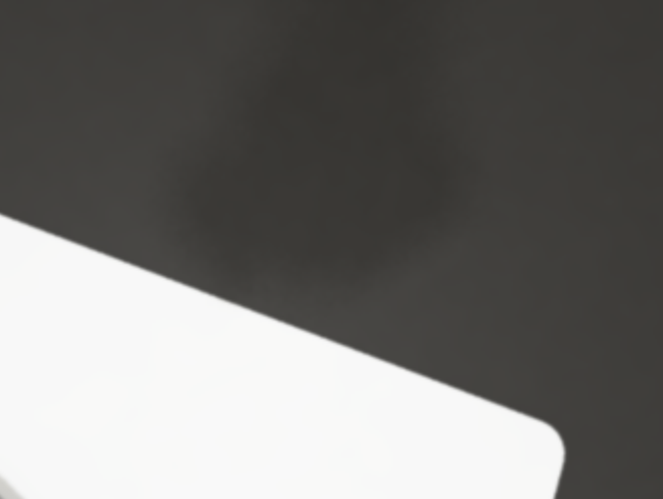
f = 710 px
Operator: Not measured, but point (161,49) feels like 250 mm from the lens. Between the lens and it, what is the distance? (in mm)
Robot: 316 mm
